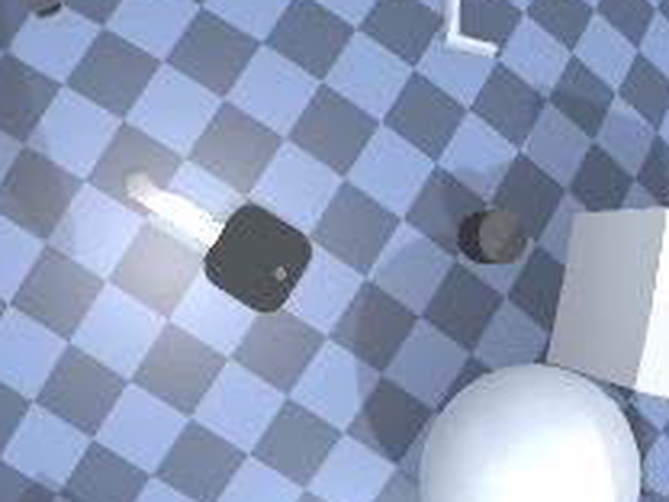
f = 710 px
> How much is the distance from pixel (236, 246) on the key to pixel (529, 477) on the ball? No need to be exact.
10 cm
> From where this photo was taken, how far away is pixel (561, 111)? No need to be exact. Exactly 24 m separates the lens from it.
24 m can't be right. It looks like about 24 cm.
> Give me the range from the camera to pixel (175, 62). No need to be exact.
21 cm
